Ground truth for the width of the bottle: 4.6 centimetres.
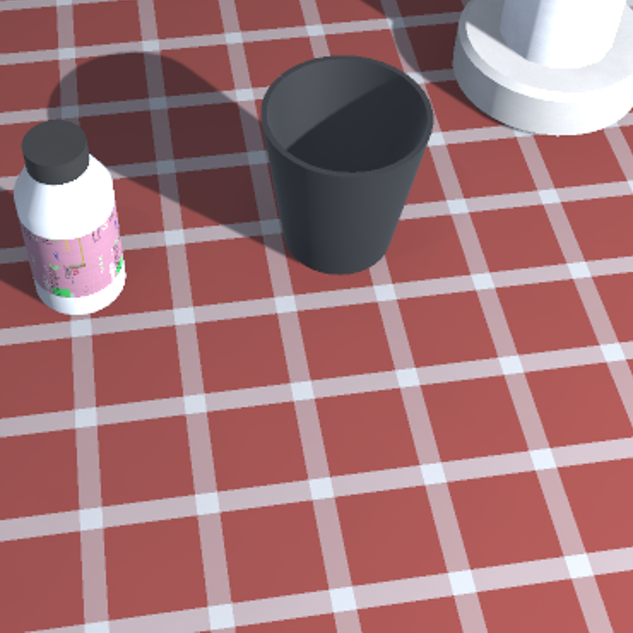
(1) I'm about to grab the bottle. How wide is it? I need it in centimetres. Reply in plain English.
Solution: 4.6 centimetres, as you mentioned.
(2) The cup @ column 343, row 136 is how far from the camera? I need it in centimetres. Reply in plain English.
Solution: That's 61.3 centimetres.
